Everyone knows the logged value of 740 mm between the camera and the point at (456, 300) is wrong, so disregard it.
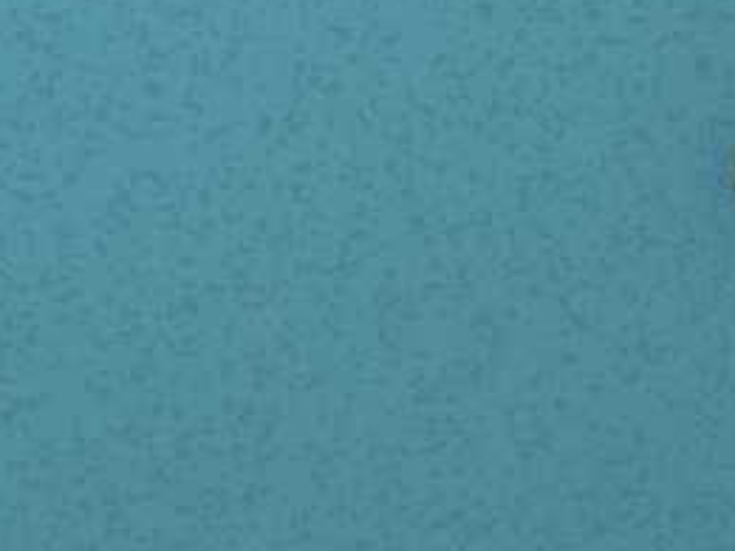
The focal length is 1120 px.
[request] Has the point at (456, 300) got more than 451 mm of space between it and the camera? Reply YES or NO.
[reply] NO
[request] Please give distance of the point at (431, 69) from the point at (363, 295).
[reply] 67 mm
